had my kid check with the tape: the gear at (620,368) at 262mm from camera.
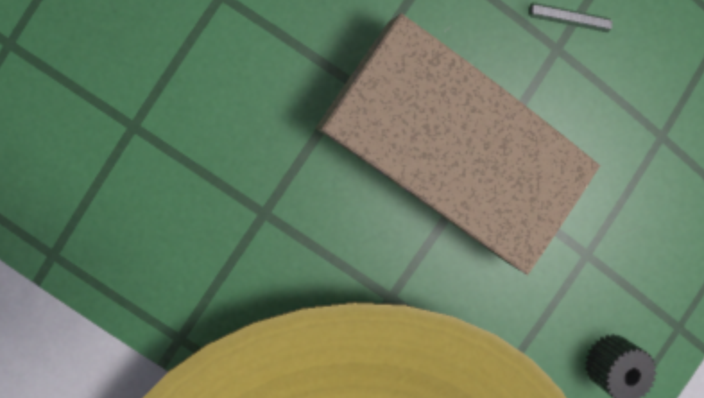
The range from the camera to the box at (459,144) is 240mm.
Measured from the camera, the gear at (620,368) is 262mm away.
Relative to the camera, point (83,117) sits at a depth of 250mm.
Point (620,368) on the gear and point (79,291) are 196mm apart.
